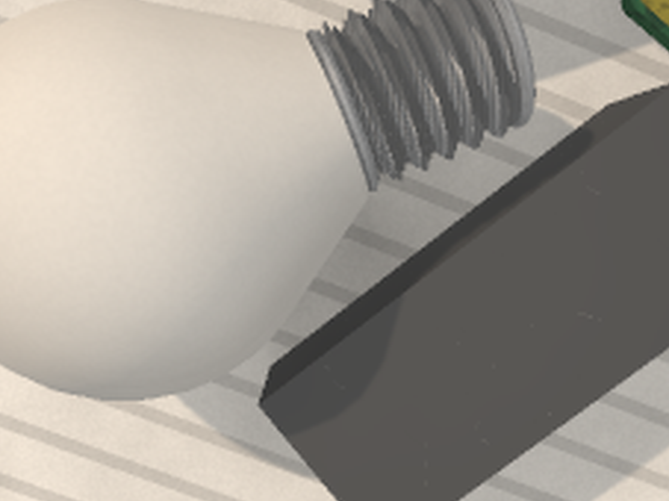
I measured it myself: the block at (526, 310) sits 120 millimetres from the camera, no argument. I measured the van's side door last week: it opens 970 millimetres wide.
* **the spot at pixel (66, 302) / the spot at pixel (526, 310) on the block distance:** 77 millimetres
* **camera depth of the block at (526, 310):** 120 millimetres
